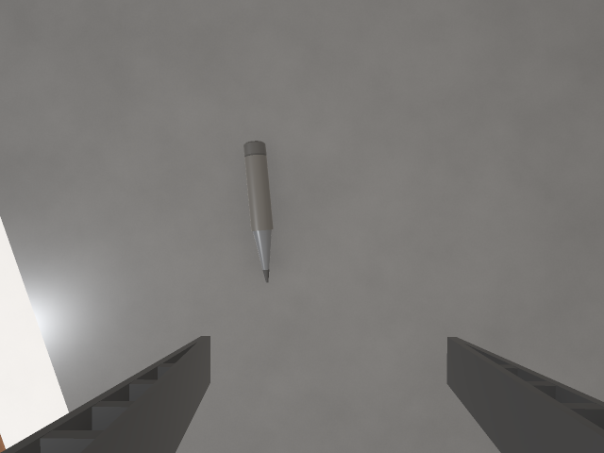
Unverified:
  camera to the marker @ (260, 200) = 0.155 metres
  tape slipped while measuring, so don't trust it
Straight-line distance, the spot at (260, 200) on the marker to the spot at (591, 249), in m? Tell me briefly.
approx 0.208 metres
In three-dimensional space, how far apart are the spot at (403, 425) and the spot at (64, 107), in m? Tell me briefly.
About 0.297 metres, straight-line.
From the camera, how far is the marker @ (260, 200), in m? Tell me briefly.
0.201 metres or so.
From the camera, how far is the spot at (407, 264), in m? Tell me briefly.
Looks like 0.212 metres.
